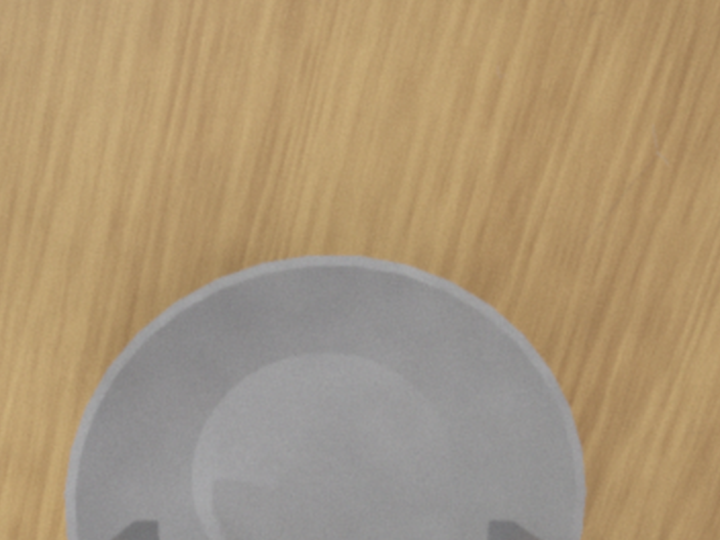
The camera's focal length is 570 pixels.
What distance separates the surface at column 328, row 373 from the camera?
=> 18.5 cm.
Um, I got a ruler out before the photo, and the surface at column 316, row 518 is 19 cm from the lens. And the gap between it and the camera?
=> 19 cm.
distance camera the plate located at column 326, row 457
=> 18.7 cm.
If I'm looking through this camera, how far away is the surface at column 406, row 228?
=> 18.4 cm.
